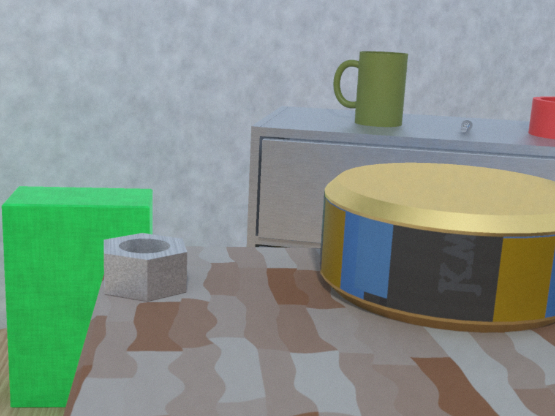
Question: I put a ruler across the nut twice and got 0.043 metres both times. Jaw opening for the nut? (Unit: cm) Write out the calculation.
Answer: Physical span ≈ 4.3 cm (from the question)
No estimate is needed, so the answer is 4.3 cm.
